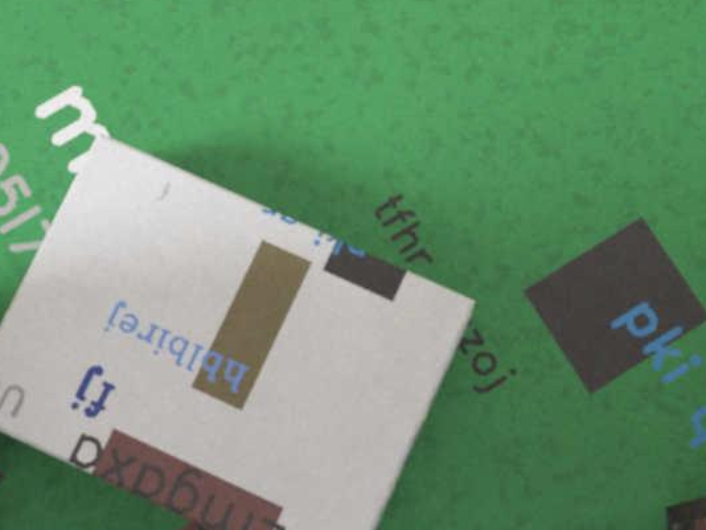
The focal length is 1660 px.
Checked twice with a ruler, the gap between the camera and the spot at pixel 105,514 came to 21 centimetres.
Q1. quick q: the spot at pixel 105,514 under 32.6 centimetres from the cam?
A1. yep

